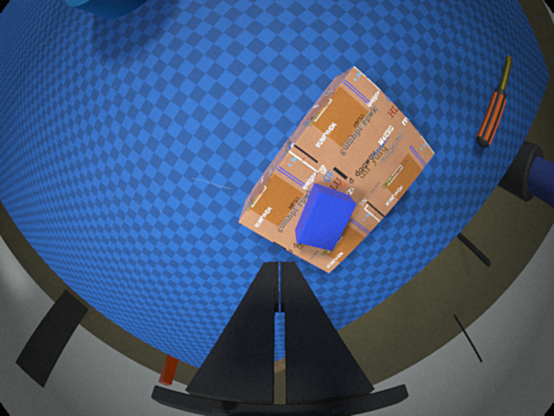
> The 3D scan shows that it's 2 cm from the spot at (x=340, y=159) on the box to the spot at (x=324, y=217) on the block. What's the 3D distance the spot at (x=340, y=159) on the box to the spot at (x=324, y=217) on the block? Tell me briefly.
2 cm, as you mentioned.
